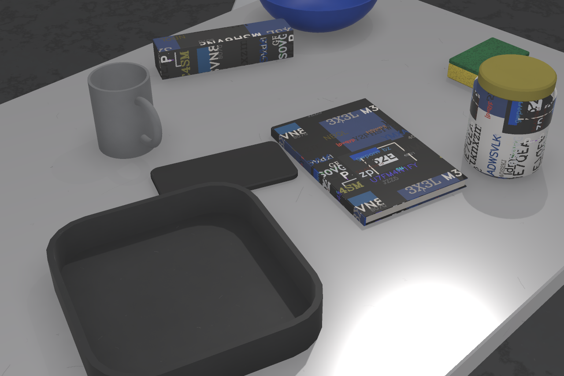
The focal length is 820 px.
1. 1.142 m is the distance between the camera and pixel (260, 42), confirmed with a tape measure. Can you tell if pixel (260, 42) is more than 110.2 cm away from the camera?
Yes.
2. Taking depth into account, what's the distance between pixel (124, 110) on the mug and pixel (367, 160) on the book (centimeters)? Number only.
28.5
